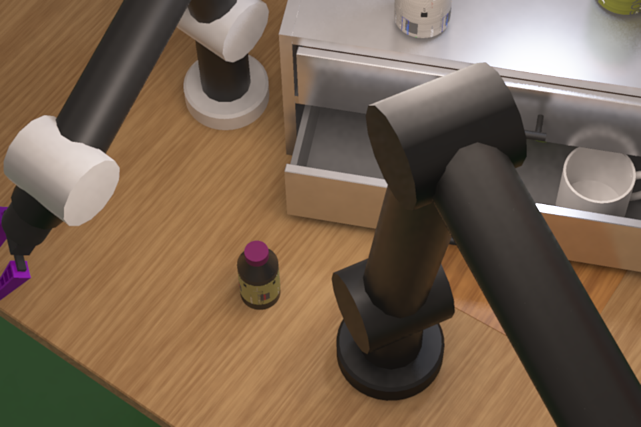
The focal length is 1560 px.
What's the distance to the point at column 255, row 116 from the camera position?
2.15 meters.
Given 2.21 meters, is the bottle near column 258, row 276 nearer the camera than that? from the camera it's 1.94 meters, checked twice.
Yes.
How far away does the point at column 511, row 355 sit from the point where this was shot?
1.97 meters.
